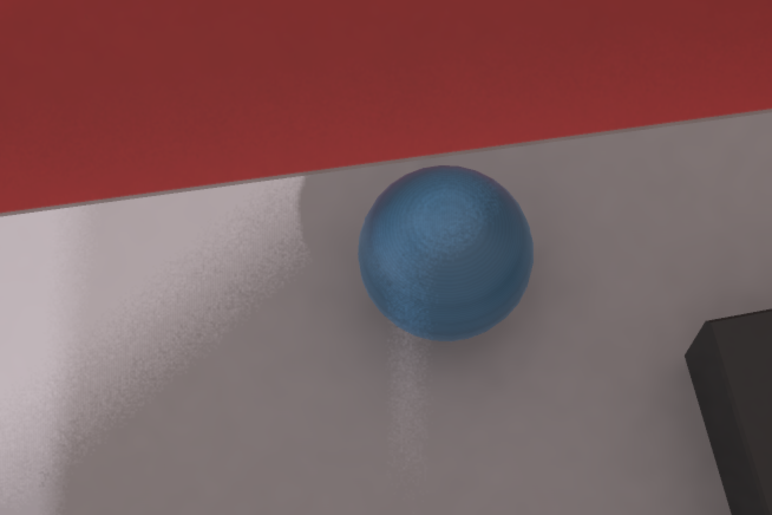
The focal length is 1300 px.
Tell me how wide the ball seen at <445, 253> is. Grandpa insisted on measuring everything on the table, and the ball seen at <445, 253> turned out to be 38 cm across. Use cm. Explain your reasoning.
38 cm can't be right, so I'll go by the picture.
Distance: about 28.6 cm
Edges: (358, 253), (532, 253)
Size in pixels = 532 - 358 = 174 px
Actual size = distance * size in pixels / focal length = 28.6 * 174 / 1300 = 3.8 cm
